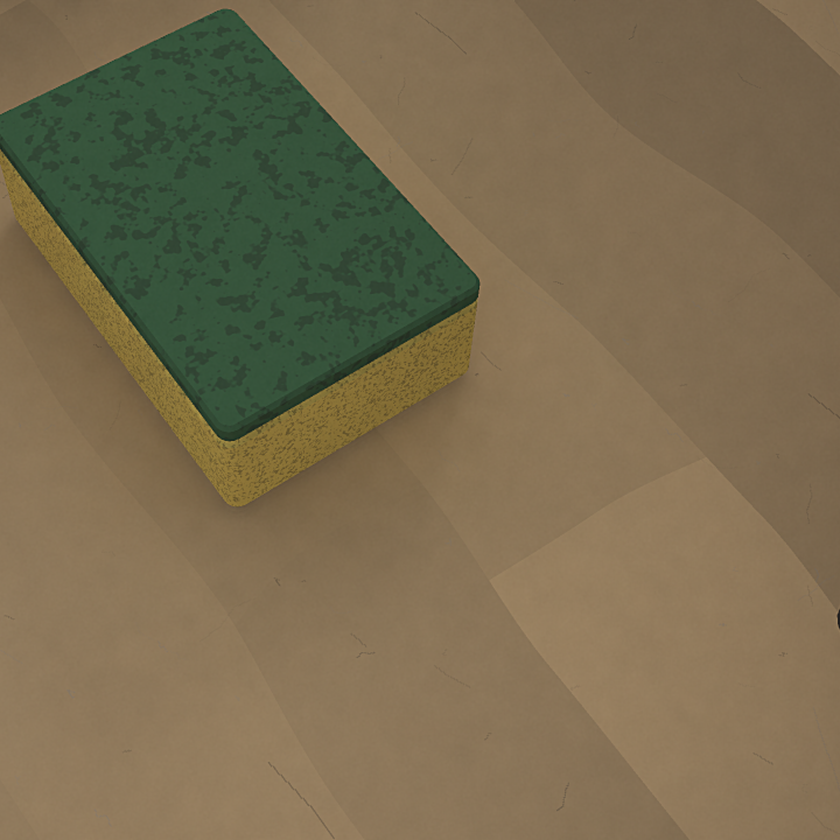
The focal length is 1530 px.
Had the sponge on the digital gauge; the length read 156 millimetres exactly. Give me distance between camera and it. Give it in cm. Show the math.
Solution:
True size = 15.6 cm (your figure)
Opposite edges: (109, 61), (378, 425)
Size in pixels = √((378 - 109)² + (425 - 61)²) = 453 px
Depth = focal length × true size / size in pixels = 1530 × 15.6 / 453 = 52.7 cm
